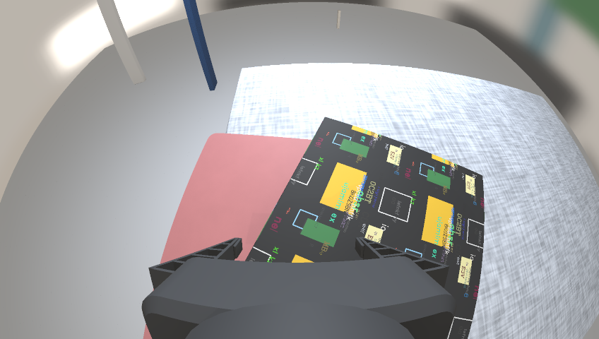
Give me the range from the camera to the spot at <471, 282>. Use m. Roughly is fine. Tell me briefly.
0.15m from the camera.
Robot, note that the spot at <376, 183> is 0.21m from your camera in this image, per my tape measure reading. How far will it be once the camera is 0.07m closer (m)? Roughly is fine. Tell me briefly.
Going by the figure you gave, it's 0.14m.
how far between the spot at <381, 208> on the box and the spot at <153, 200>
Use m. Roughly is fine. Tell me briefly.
It comes to 1.39m.
